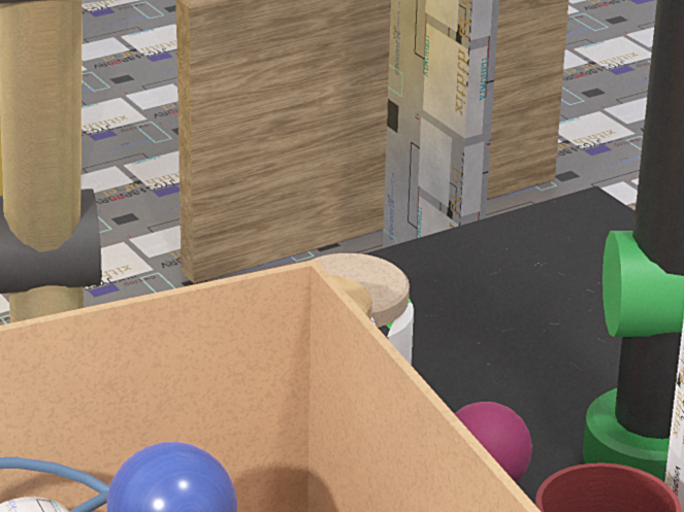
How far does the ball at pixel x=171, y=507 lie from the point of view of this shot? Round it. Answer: 107cm
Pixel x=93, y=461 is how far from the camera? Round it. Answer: 119cm
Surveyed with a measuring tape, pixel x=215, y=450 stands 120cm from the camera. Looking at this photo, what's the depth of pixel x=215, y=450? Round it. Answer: 120cm
